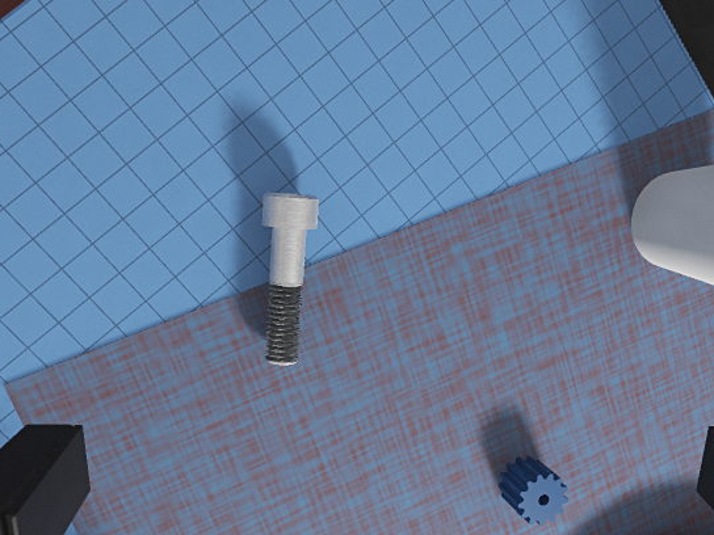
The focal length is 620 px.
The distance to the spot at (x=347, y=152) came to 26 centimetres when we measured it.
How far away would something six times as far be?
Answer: 156 centimetres
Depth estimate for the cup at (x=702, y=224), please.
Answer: 25.1 centimetres
